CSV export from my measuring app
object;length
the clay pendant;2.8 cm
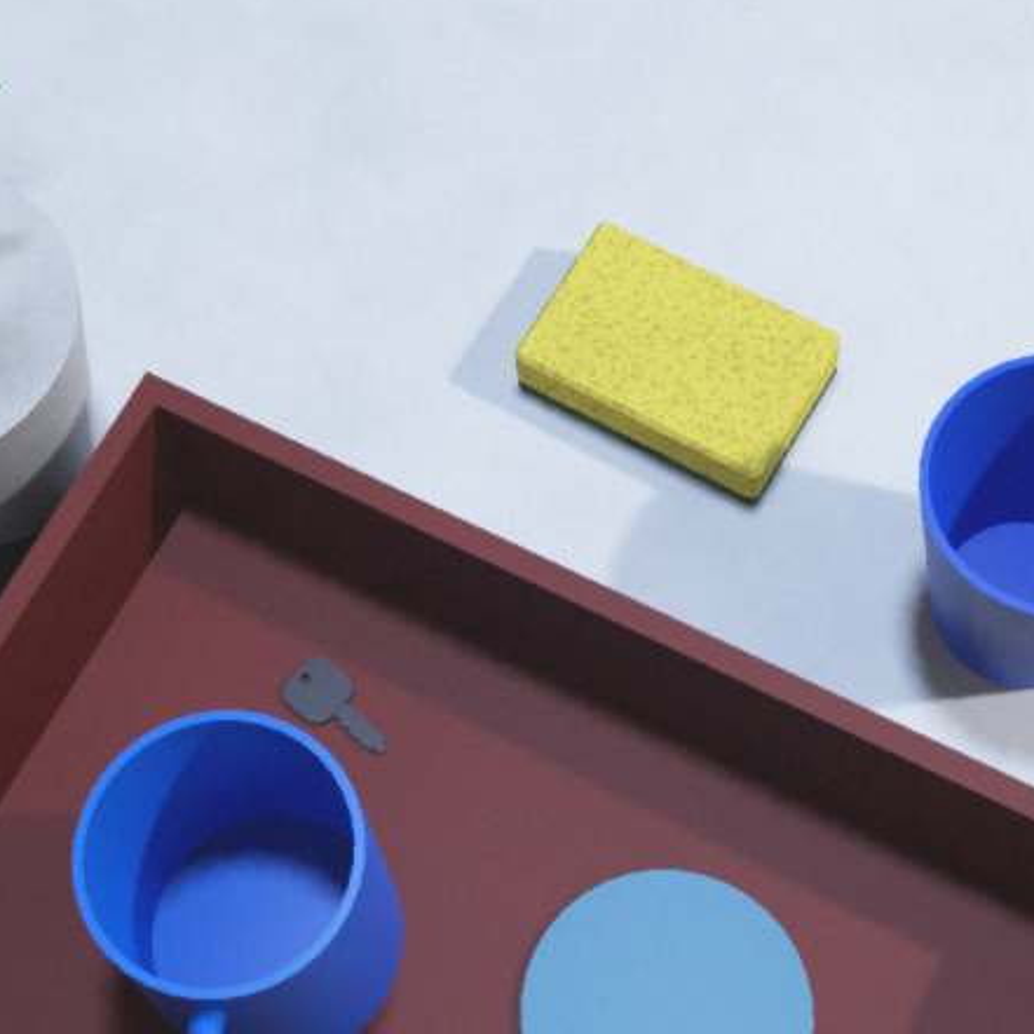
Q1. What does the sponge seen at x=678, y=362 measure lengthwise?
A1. 10.2 cm

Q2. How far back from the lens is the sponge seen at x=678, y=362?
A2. 84.2 cm

